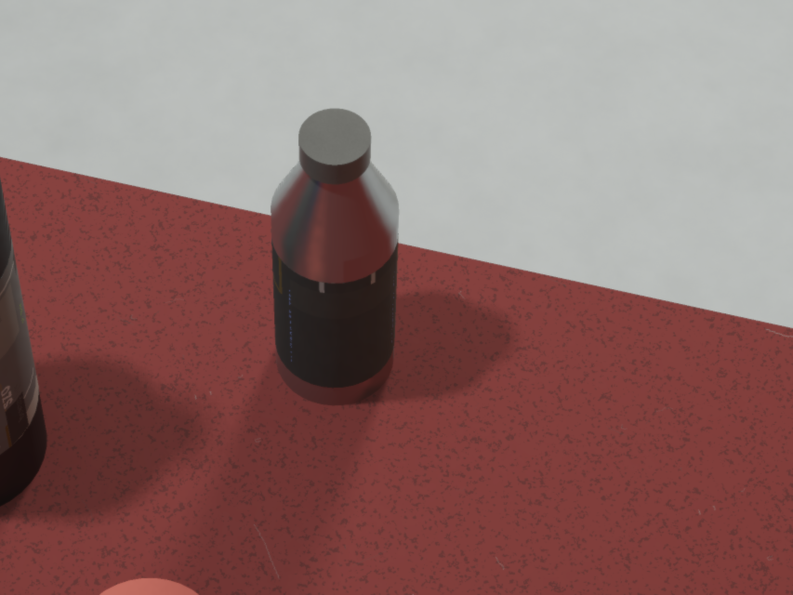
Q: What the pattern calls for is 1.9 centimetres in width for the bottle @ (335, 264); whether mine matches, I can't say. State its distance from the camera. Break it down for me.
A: Actual span ≈ 5.4 cm
Endpoints: (272, 256), (397, 256)
Span in pixels = 397 - 272 = 125 px
Focal length ≈ 2440 px
Depth = focal length · actual span / span in pixels = 2440 · 5.4 / 125 = 105.4 cm
